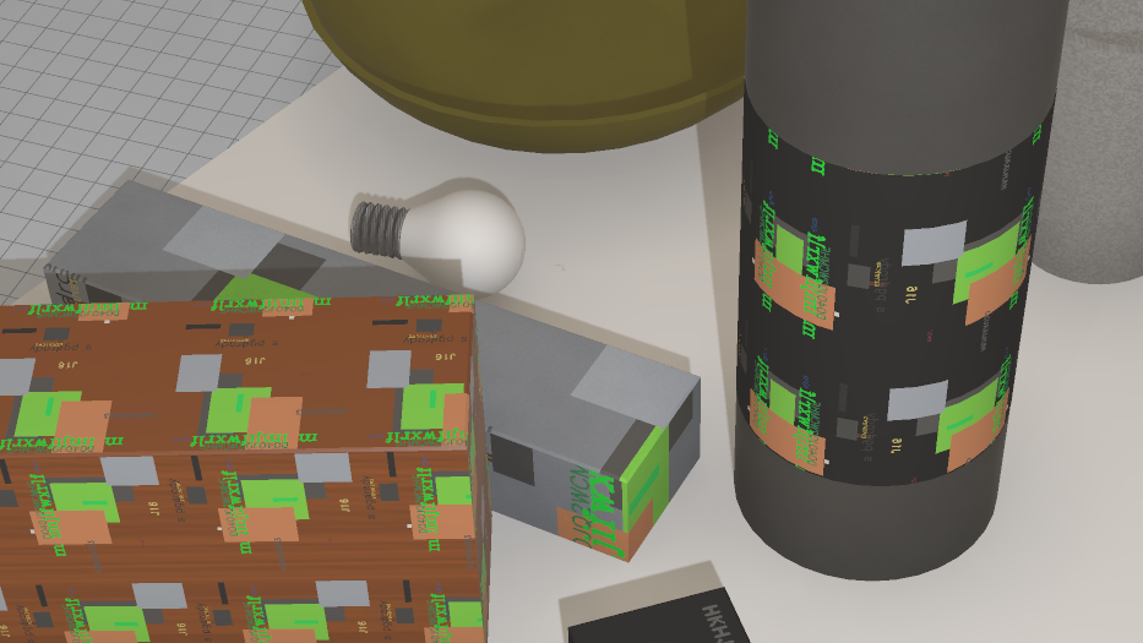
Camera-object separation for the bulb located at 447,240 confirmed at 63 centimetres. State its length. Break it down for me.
Depth = 63.0 cm, as given
Endpoints: (358, 204), (523, 259)
Span in the image = √((523 - 358)² + (259 - 204)²) = 174 px
Focal length ≈ 2440 px
True span = depth × span in the image / focal length = 63.0 × 174 / 2440 = 4.5 cm
